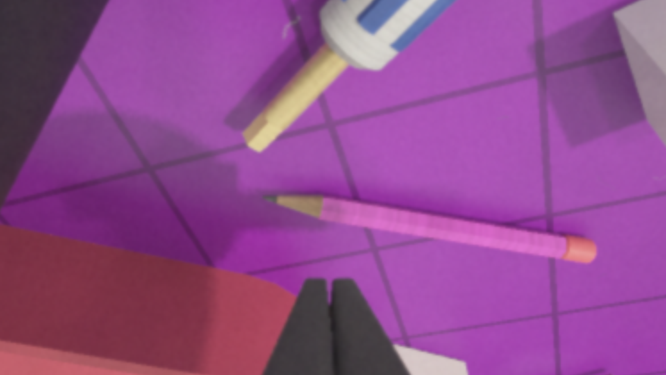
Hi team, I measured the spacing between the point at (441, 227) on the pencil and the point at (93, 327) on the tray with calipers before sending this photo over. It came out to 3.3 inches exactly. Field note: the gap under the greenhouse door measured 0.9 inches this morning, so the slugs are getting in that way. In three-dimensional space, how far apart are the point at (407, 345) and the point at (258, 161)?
3.4 inches
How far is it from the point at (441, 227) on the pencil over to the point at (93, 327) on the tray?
3.3 inches
